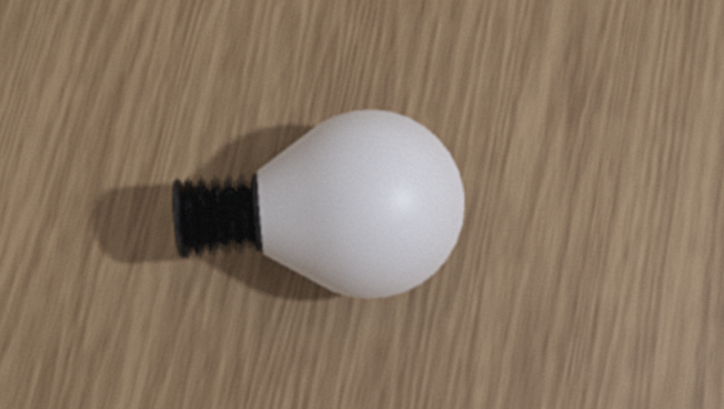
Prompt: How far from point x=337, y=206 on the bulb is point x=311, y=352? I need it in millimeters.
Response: 68

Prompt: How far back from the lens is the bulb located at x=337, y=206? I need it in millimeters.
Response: 316

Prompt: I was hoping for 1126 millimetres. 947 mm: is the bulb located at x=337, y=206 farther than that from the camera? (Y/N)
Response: N

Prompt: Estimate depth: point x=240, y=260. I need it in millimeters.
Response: 368

